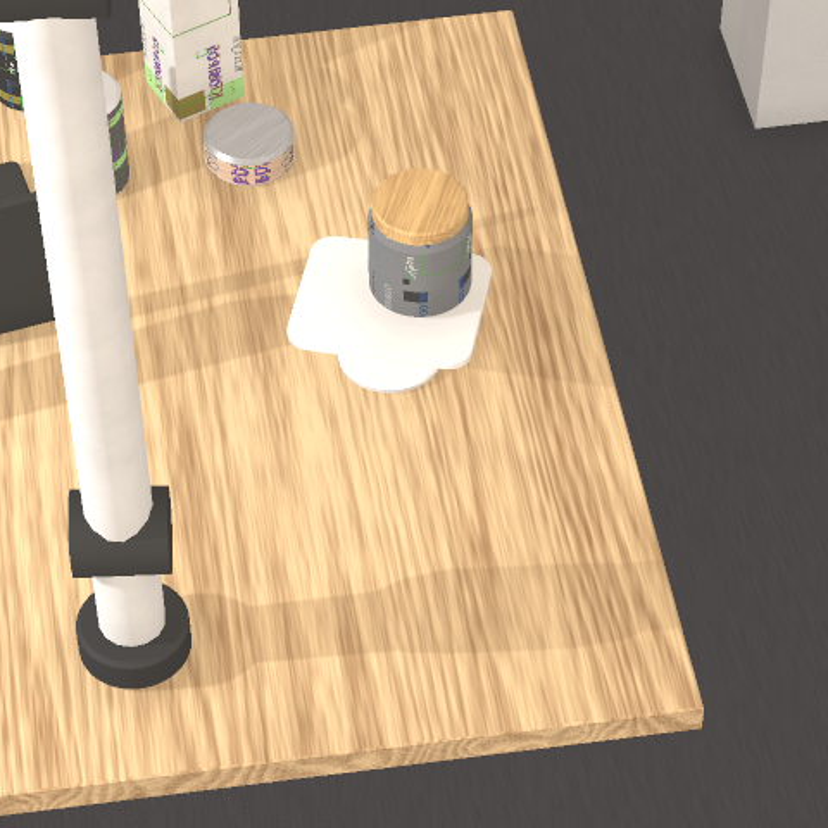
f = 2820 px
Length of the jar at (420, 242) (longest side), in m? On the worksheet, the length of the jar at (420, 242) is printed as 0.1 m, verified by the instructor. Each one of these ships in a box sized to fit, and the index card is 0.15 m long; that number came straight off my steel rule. 0.1
